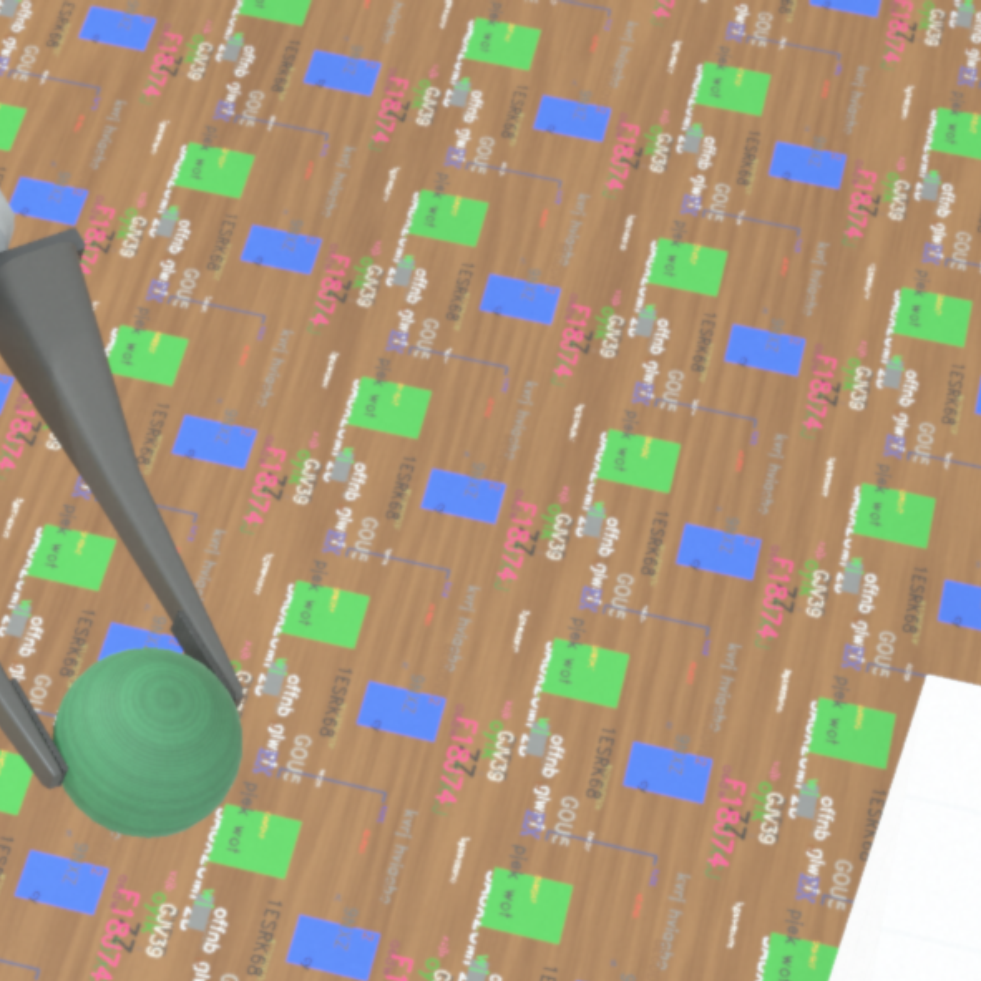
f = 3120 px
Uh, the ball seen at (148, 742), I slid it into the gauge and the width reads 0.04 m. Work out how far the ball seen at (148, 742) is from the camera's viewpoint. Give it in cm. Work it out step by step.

Physical size = 4.0 cm (as stated)
Endpoints: (55, 742), (241, 742)
Size in pixels = 241 - 55 = 186 px
Depth = focal length · physical size / size in pixels = 3120 · 4.0 / 186 = 67.1 cm
